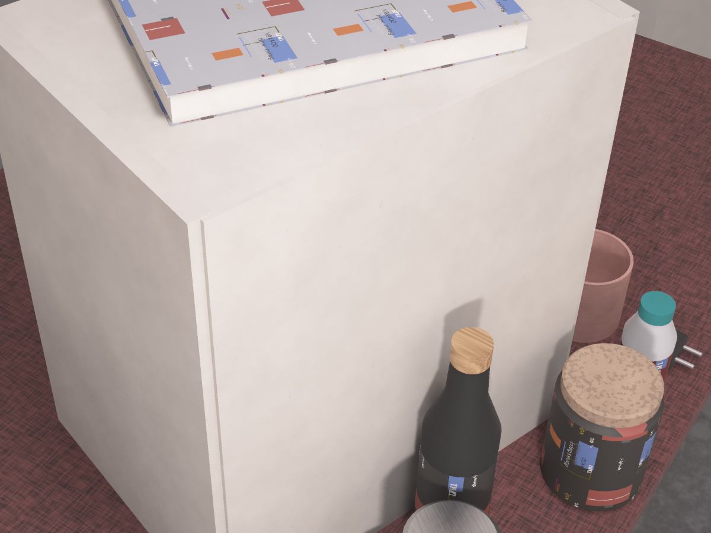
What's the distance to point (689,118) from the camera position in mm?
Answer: About 1469 millimeters
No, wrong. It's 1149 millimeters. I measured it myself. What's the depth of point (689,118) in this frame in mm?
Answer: 1149 millimeters
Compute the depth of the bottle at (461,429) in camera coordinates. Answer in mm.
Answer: About 710 millimeters
